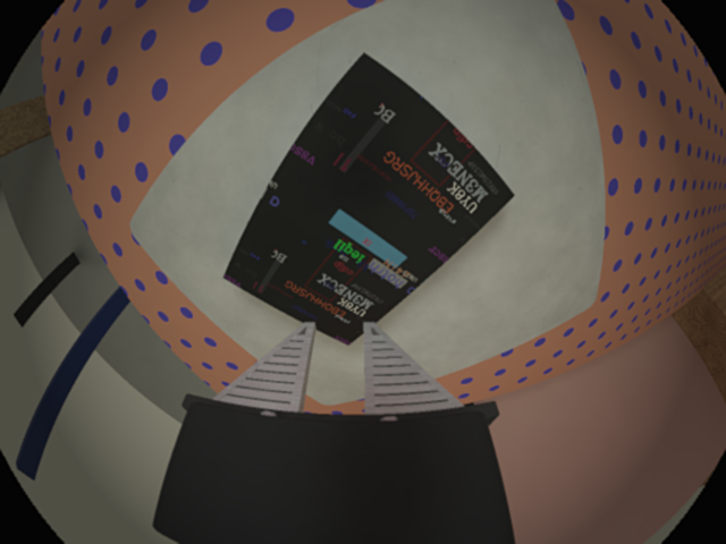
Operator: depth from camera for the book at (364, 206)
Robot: 0.155 m
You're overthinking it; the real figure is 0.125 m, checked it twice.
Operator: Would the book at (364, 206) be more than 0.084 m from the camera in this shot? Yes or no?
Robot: Yes
